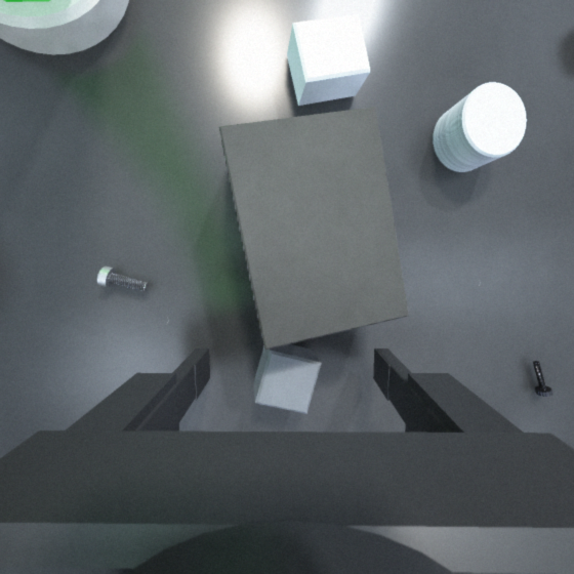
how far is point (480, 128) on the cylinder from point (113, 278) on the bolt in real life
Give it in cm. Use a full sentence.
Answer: From point (113, 278) on the bolt to point (480, 128) on the cylinder it is 23 cm.
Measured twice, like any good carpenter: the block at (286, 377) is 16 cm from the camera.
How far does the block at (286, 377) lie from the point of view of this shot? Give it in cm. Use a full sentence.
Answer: Along the camera's viewing axis, the block at (286, 377) is 16 cm out.
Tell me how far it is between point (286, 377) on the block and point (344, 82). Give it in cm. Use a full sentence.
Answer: The distance from point (286, 377) on the block to point (344, 82) is 18 cm.
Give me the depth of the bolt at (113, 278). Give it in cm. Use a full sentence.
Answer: Measured from the camera, the bolt at (113, 278) is 16 cm away.
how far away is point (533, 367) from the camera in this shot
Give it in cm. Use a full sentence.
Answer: In camera coordinates, point (533, 367) has a depth of 22 cm.
